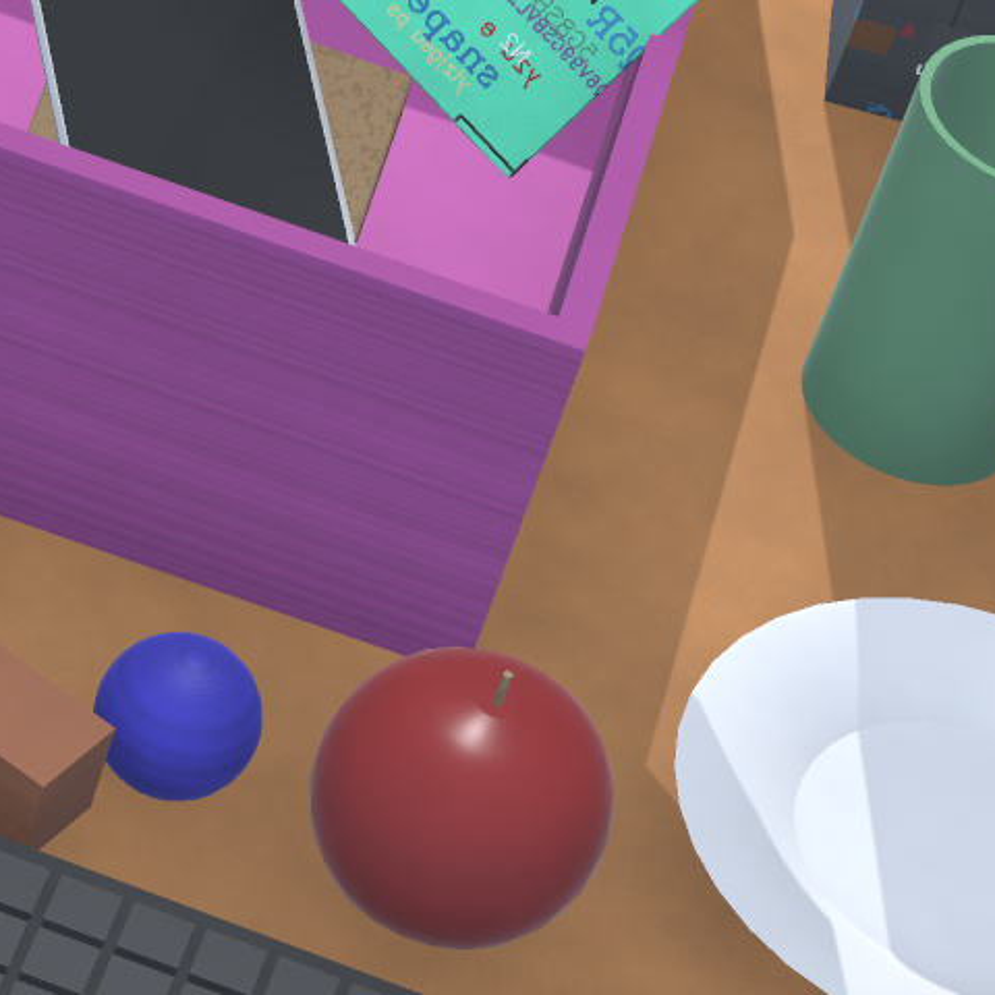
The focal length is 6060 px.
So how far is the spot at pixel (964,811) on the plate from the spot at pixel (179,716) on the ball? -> 0.23 m.
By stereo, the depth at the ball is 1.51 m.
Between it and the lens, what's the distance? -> 1.51 m.
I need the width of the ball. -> 0.04 m.
